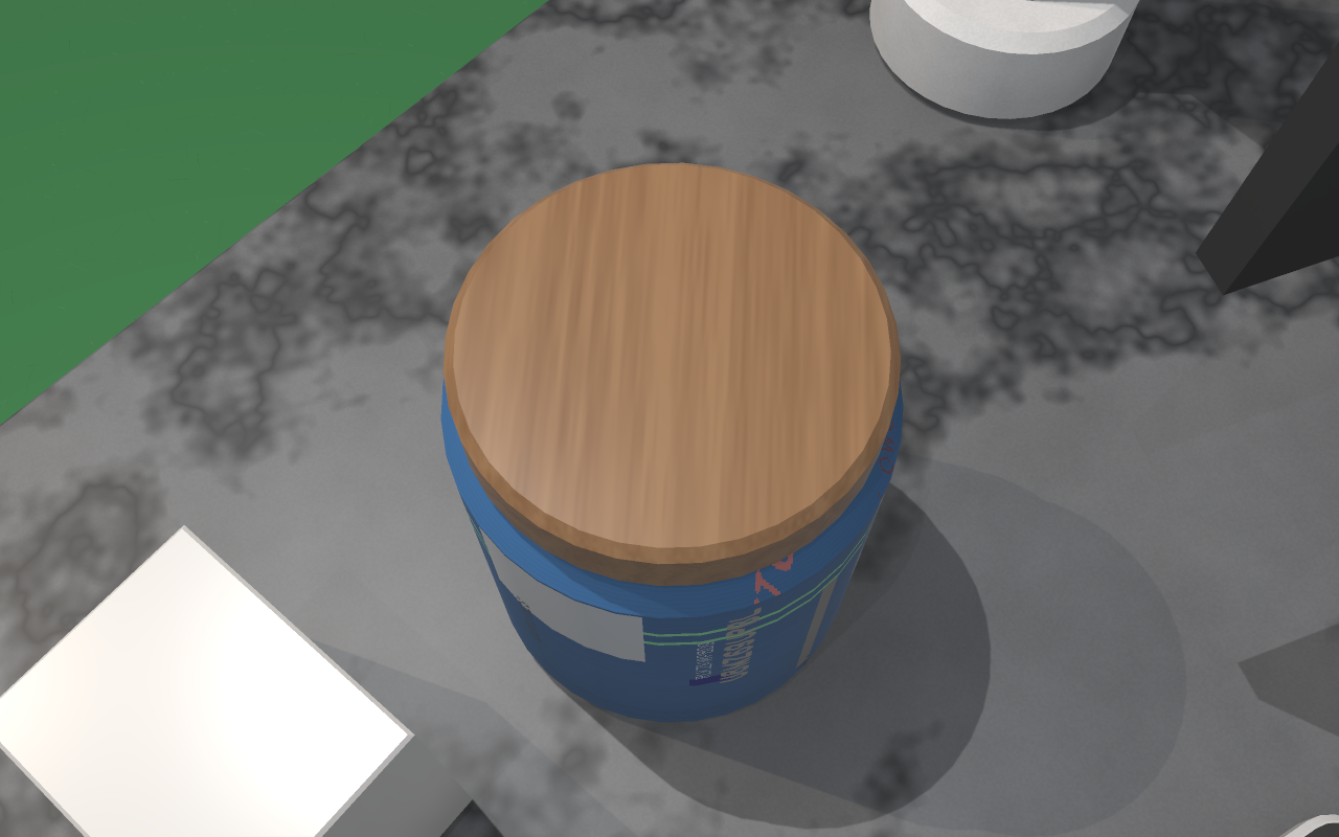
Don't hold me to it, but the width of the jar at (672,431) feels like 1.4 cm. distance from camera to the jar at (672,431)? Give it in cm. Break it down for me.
True size: about 8.2 cm
Endpoints: (445, 442), (900, 442)
Apparent size = 900 - 445 = 455 px
Focal length: about 1240 px
Distance from the camera = focal length * true size / apparent size = 1240 * 8.2 / 455 = 22.3 cm
